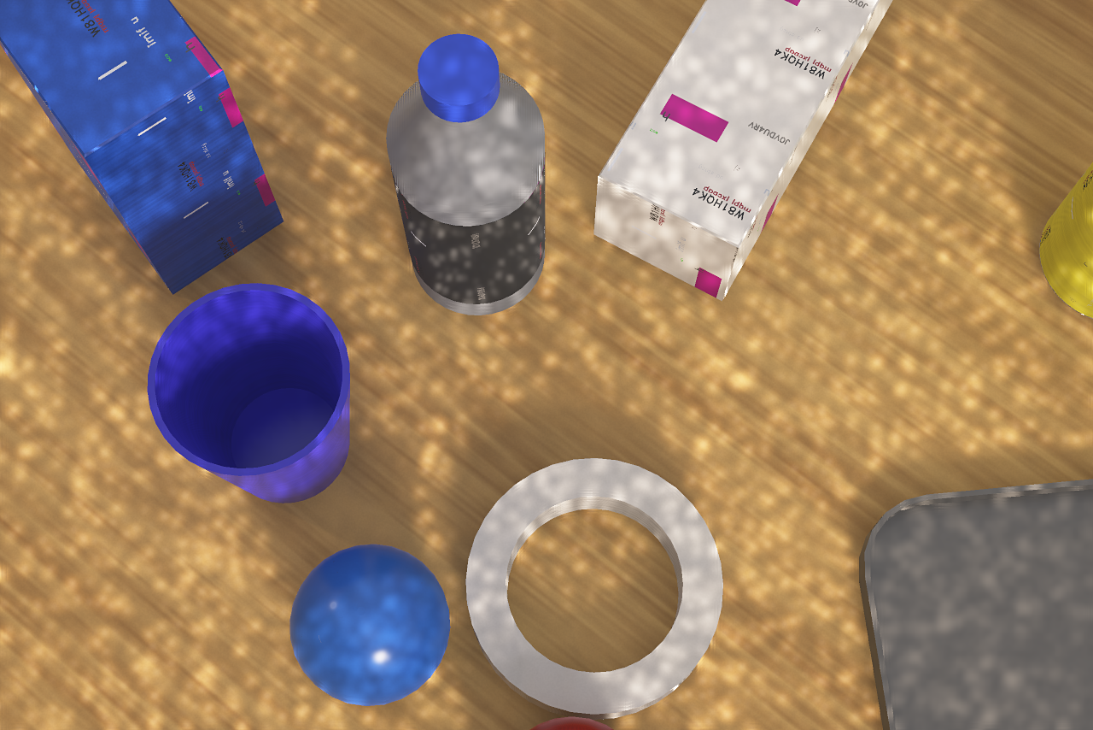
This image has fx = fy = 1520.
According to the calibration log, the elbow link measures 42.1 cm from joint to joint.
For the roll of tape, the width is 11 cm.
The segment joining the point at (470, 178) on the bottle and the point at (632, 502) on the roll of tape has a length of 16.5 cm.
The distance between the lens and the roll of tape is 66.3 cm.
